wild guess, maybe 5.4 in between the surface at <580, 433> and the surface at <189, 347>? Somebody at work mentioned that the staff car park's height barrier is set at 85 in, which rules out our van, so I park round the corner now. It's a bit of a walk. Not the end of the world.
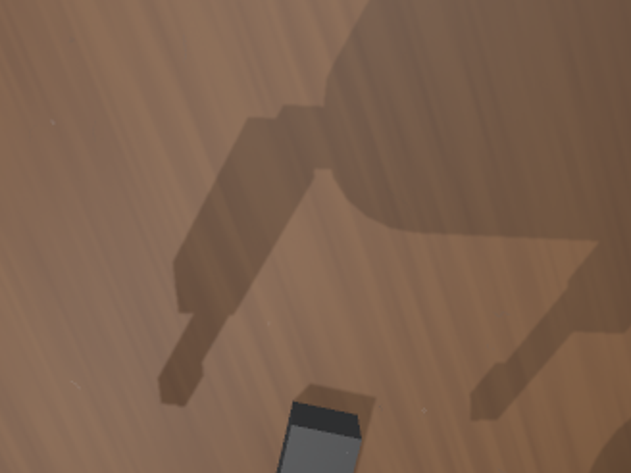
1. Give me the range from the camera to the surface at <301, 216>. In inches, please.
Looks like 6.8 in.
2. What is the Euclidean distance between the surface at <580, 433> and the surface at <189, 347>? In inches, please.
Just about 4.7 in.
